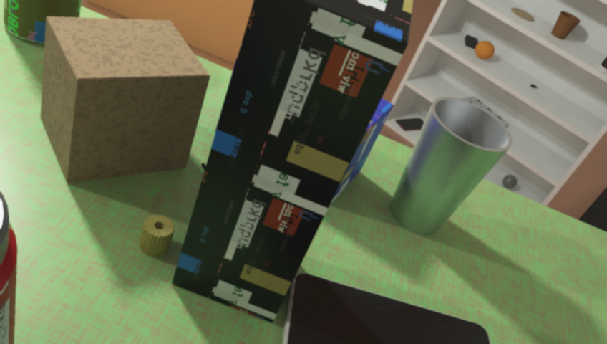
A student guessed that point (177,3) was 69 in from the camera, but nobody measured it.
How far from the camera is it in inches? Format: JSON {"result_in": 92.8}
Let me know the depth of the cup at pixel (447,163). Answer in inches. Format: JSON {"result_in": 18}
